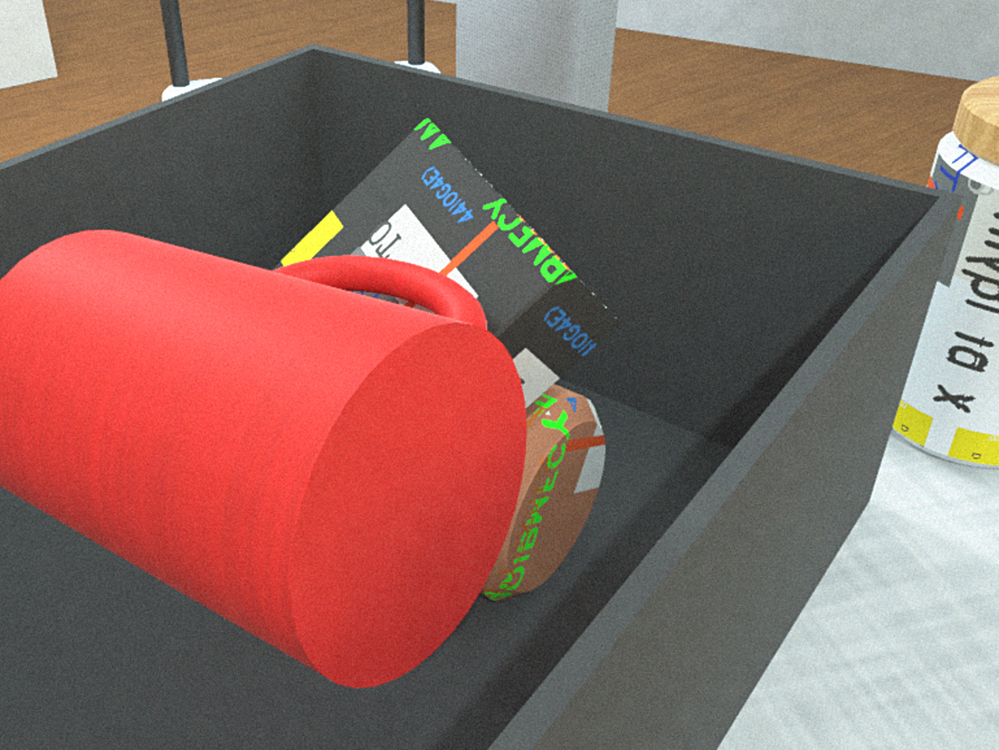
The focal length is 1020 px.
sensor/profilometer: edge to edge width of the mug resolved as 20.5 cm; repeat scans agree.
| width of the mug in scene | 20.5 cm |
